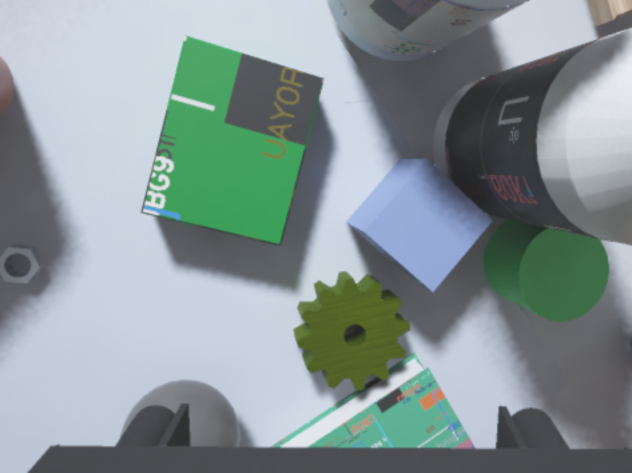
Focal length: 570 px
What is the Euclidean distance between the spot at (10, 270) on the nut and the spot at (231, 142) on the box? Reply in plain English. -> Between the spot at (10, 270) on the nut and the spot at (231, 142) on the box, the distance is 96 mm.
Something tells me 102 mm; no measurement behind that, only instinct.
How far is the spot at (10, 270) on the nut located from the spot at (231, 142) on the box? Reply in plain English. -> As the crow flies, the spot at (10, 270) on the nut to the spot at (231, 142) on the box is 96 mm.
